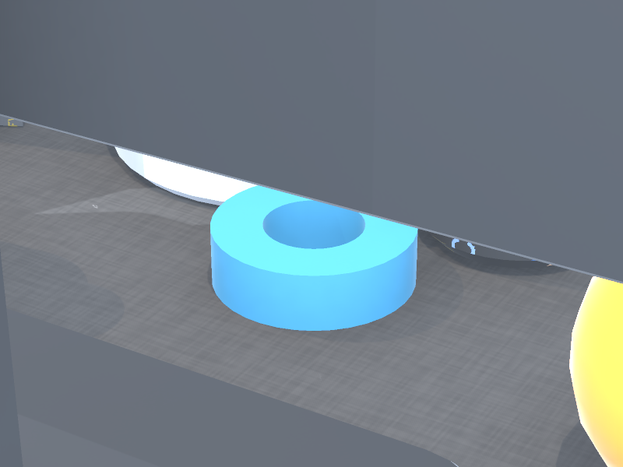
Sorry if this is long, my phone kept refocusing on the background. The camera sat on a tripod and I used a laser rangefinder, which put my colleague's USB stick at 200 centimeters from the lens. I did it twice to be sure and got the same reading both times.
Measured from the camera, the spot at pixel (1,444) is 35.8 centimeters away.
